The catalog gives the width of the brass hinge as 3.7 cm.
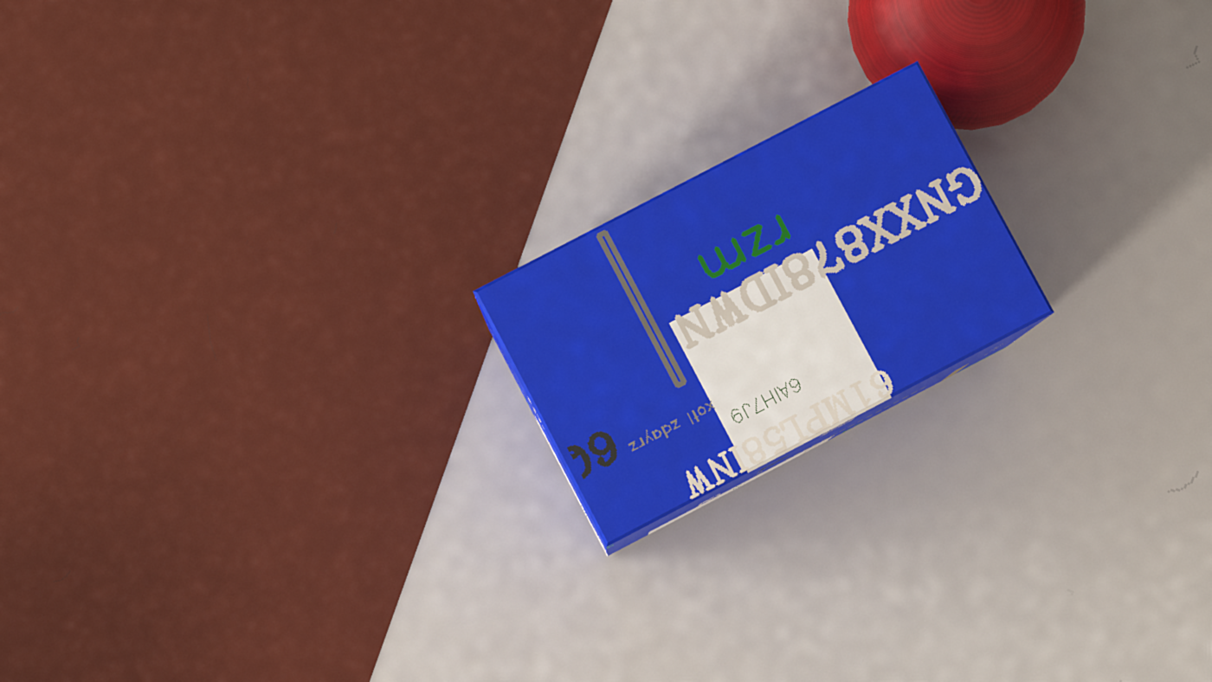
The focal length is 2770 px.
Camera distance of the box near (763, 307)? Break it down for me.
Real span ~ 7.2 cm
Edges: (695, 175), (832, 437)
Apparent span = sqrt((832 - 695)**2 + (437 - 175)**2) = 296 px
Distance = focal length * real span / apparent span = 2770 * 7.2 / 296 = 67.4 cm
